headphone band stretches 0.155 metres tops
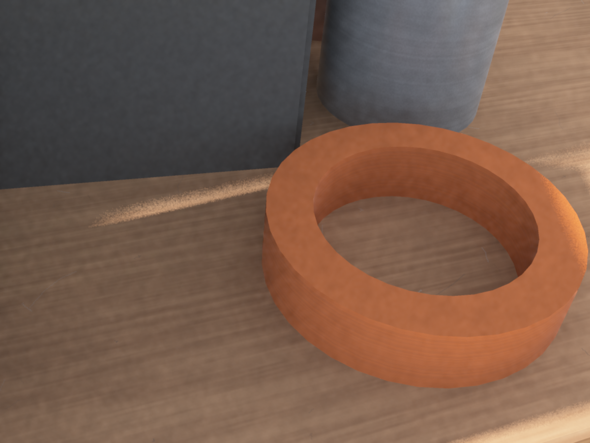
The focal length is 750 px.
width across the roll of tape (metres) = 0.1
